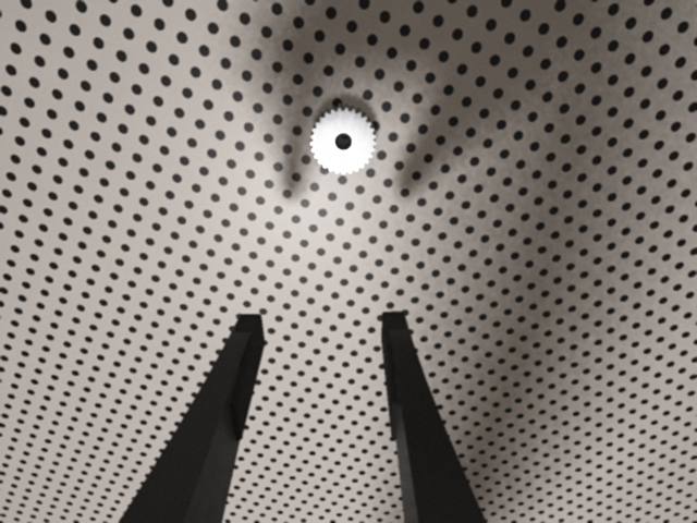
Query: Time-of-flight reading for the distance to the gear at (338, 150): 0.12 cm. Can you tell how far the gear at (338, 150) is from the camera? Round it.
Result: That 0.12 cm doesn't fit this picture. I'd estimate 19 cm.
